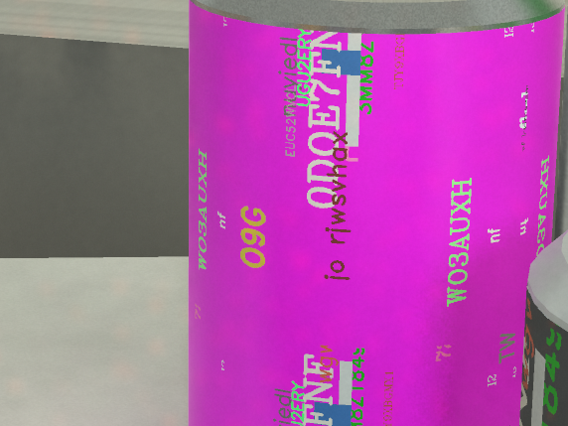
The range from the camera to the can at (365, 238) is 382 mm.
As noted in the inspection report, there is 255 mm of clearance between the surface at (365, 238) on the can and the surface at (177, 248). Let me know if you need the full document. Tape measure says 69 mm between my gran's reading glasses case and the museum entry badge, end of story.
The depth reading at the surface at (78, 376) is 498 mm.
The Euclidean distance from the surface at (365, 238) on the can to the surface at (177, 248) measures 255 mm.
